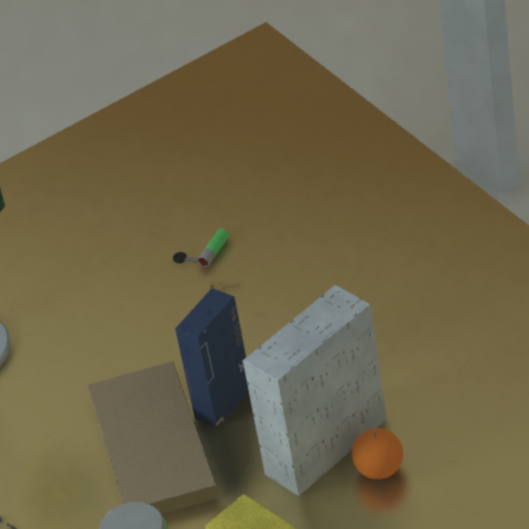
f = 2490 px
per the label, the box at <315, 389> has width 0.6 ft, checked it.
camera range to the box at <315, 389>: 9.7 ft
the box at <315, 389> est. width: 0.6 ft
